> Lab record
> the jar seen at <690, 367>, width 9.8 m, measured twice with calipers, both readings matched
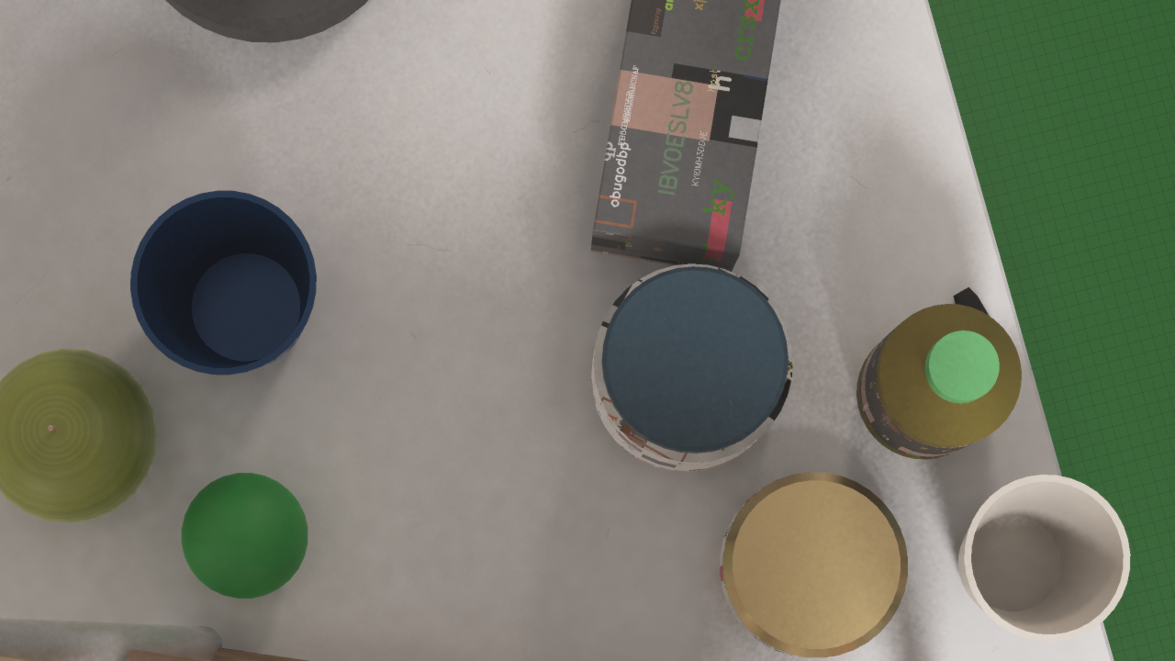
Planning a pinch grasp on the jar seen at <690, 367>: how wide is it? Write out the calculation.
9.8 m can't be right, so I'll go by the picture.
Depth ≈ 124.6 cm
Opposite edges: (615, 440), (763, 293)
Span in pixels = √((763 - 615)² + (440 - 293)²) = 209 px
Focal length ≈ 2800 px
Actual span = depth · span in pixels / focal length = 124.6 · 209 / 2800 = 9.3 cm
